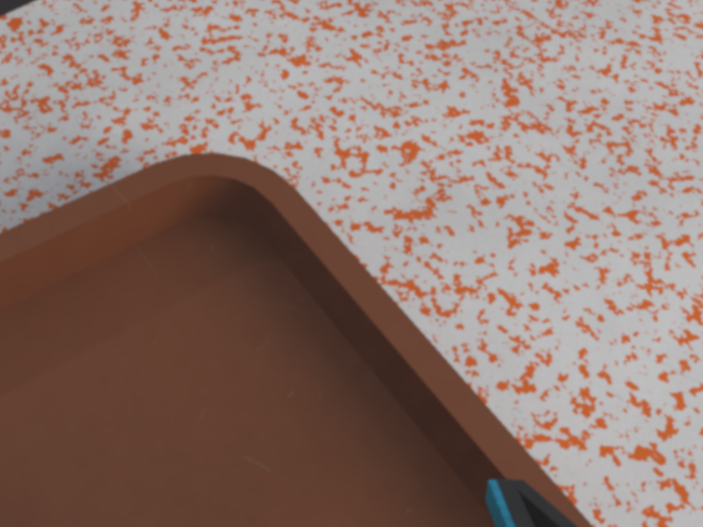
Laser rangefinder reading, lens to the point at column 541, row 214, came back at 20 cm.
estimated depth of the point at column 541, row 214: 20 cm
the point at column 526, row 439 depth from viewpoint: 16 cm
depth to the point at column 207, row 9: 23 cm
